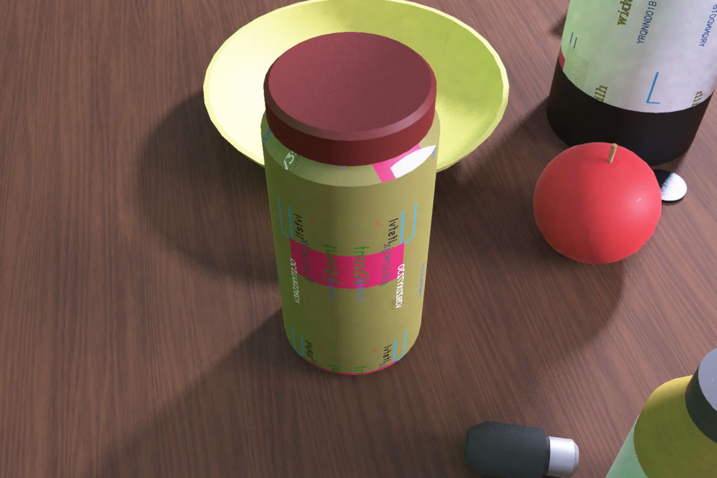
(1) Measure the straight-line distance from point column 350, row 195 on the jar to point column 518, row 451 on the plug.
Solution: 5 inches.
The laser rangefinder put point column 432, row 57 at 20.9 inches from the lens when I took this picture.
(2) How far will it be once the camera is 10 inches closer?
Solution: 10.9 inches.
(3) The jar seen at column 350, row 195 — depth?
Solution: 11.3 inches.
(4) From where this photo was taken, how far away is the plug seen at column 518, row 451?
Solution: 13.2 inches.
